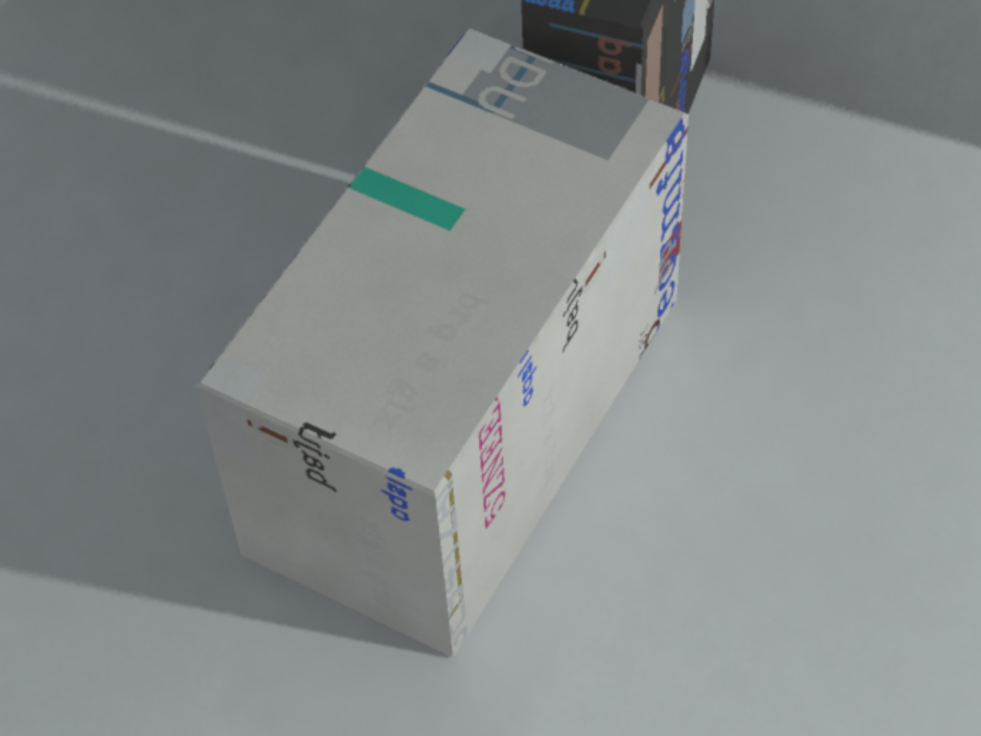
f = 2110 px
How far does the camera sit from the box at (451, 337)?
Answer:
roughly 0.467 m
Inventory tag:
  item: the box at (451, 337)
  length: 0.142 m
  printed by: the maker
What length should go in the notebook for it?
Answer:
0.142 m
